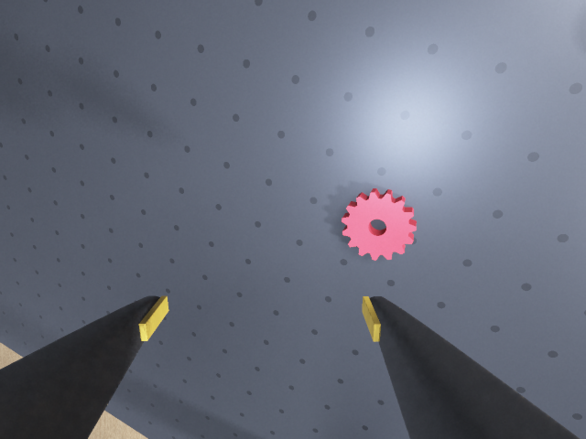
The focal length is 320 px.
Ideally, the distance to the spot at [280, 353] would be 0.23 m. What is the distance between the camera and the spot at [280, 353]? 0.279 m
